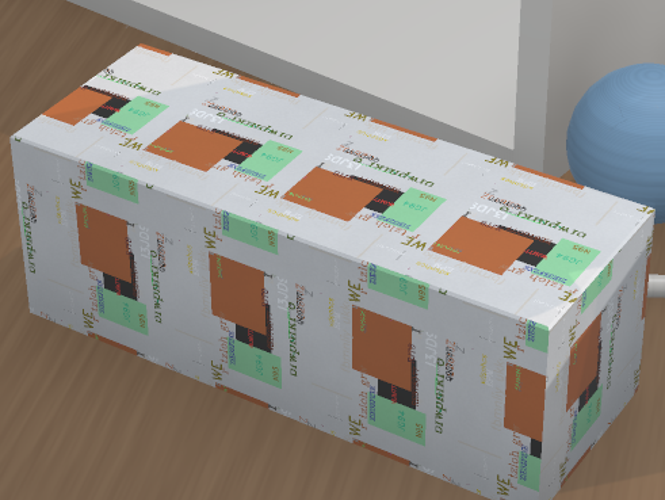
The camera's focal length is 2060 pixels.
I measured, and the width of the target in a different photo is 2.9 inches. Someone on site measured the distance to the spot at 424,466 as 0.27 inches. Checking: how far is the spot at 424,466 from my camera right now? 0.27 inches can't be right. It looks like about 24.6 inches.
